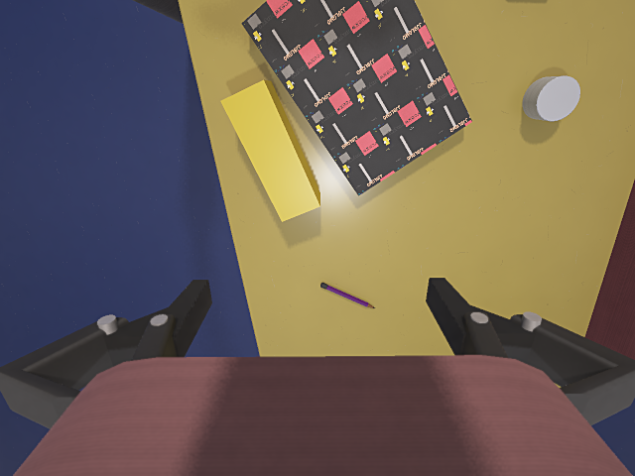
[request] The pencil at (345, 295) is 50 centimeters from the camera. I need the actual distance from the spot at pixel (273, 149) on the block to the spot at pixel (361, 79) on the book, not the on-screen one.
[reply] approximately 12.4 centimeters
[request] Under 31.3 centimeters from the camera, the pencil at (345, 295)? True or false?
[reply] false
